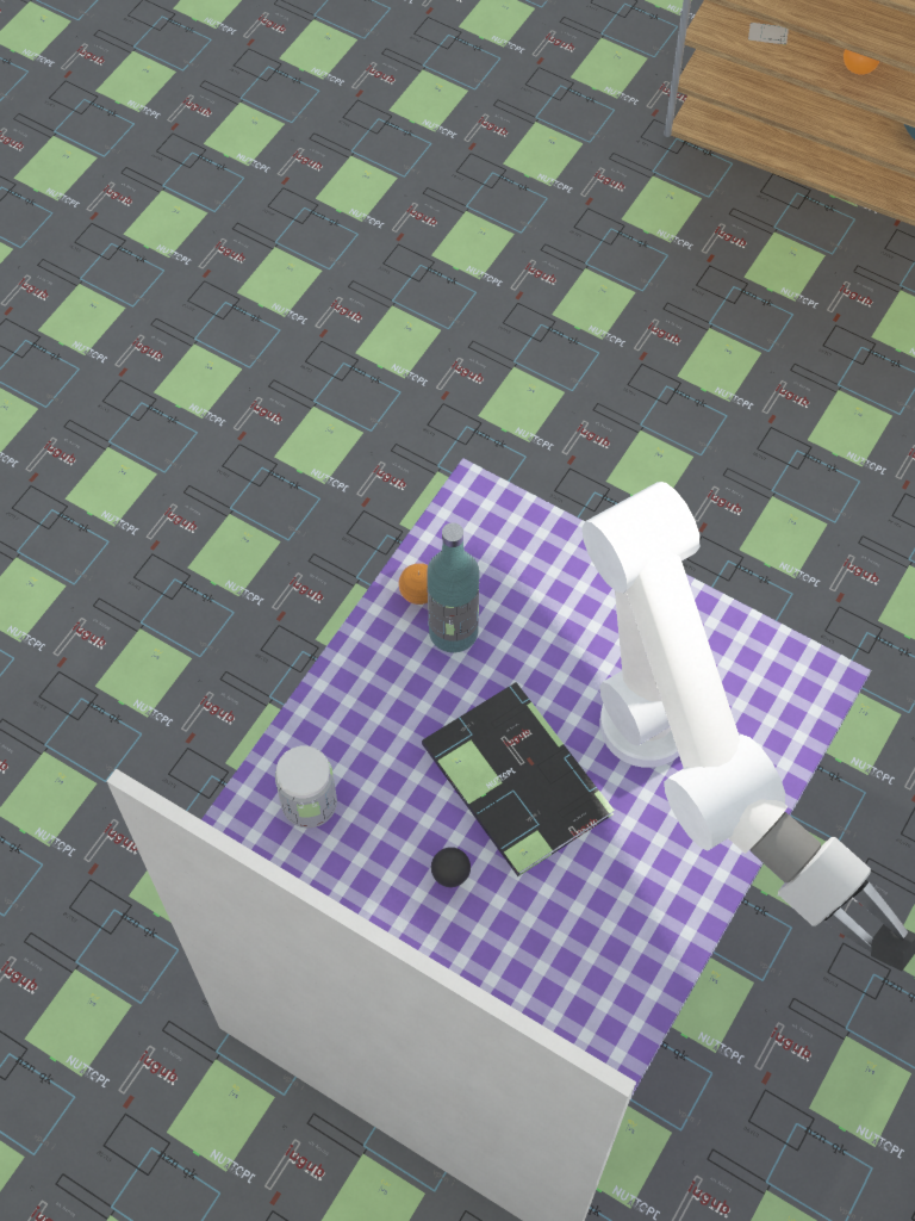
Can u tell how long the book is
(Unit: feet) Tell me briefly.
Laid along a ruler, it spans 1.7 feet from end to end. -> 1.7 feet end to end.
